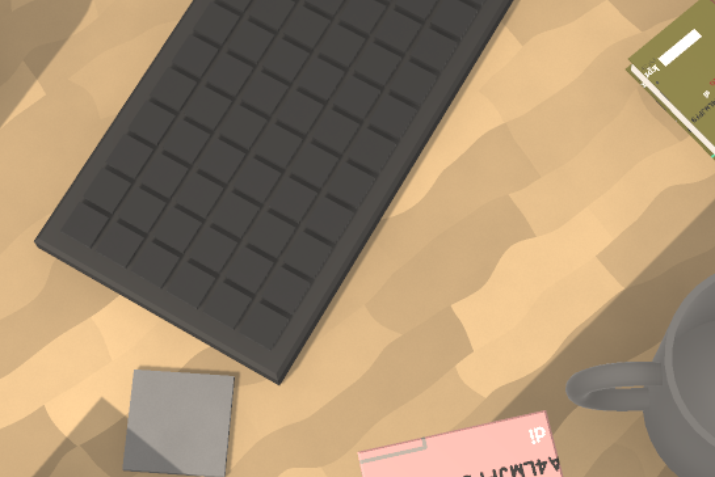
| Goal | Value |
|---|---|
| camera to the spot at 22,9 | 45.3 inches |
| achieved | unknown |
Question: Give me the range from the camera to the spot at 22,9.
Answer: 35.1 inches.

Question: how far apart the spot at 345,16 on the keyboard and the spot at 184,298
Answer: 6 inches.

